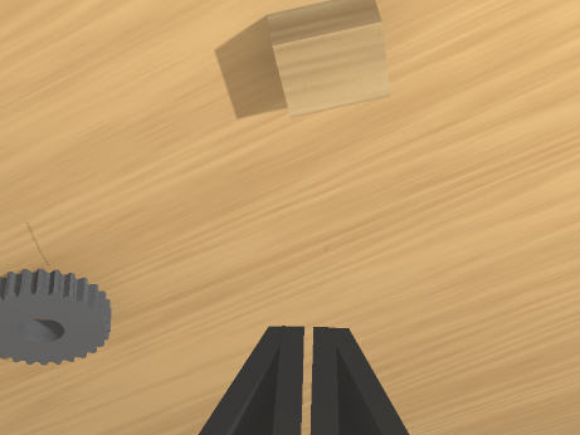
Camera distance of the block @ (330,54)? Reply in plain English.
The camera sees the block @ (330,54) at a depth of 17.3 cm.

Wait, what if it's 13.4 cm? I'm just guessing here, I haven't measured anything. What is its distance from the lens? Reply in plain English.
The block @ (330,54) sits 17.3 cm from the camera.

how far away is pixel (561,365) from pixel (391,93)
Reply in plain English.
Taking depth into account, pixel (391,93) and pixel (561,365) are 17.9 cm apart.

